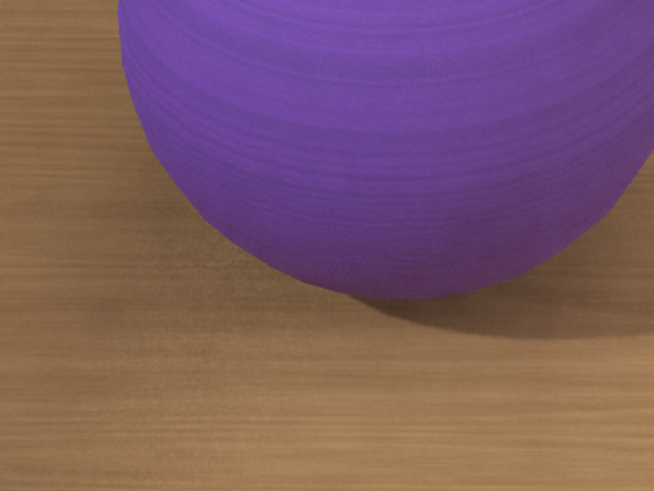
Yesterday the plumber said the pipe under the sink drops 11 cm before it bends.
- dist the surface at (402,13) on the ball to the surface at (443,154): 1.7 cm
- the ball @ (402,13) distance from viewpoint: 38.8 cm
